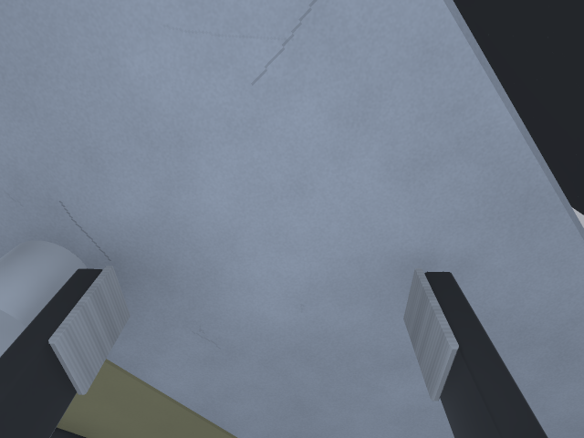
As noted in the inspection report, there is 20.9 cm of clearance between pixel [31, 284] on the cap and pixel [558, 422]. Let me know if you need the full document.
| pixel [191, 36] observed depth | 7.9 cm |
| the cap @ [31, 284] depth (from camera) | 9.5 cm |
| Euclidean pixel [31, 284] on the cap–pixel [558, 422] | 20.9 cm |
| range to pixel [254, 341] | 12.9 cm |
